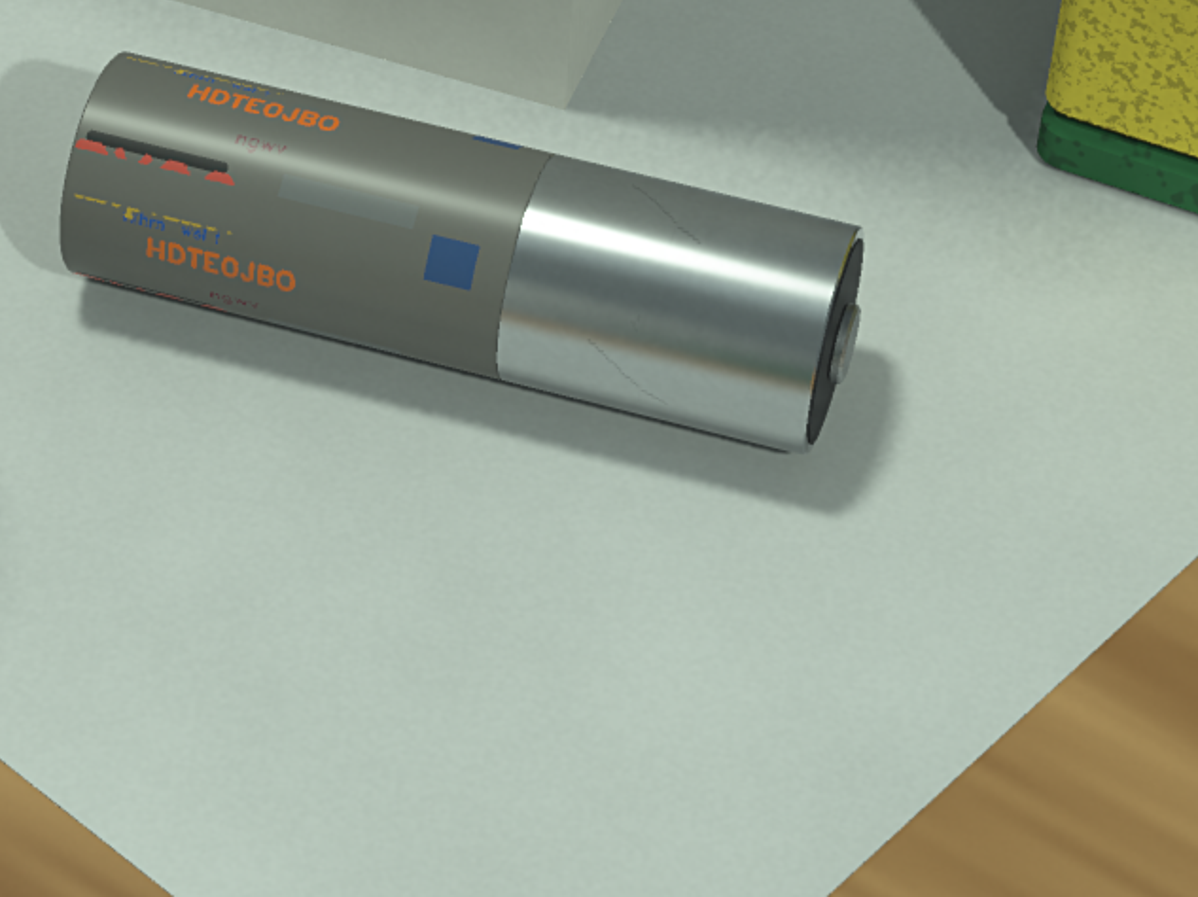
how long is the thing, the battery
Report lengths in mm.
approx. 72 millimetres
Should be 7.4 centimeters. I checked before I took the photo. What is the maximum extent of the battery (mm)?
74 millimetres
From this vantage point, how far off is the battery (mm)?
approx. 422 millimetres
